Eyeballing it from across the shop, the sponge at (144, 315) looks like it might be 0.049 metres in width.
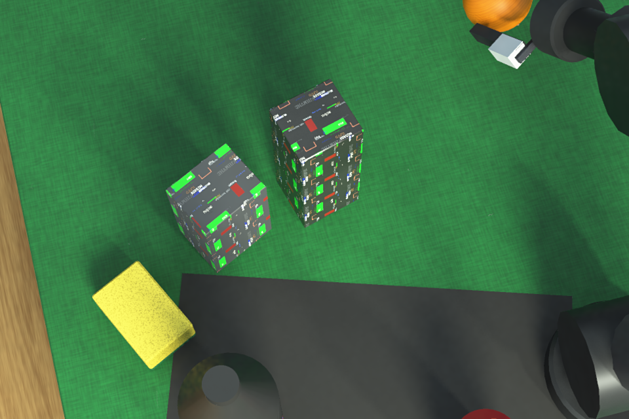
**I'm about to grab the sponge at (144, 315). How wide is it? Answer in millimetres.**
Something like 62 mm.

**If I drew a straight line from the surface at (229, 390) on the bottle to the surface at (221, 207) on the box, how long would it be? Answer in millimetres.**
Somewhere around 291 mm.

